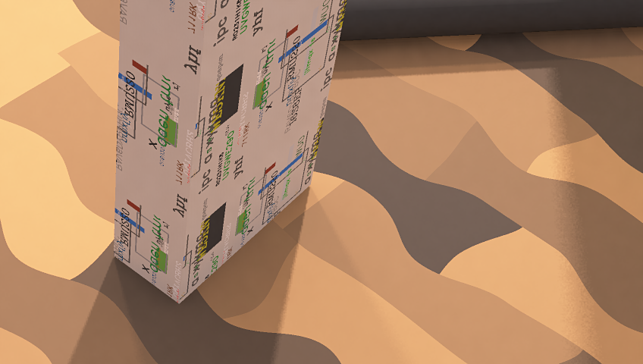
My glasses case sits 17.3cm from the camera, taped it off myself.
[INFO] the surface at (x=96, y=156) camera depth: 57.4cm.
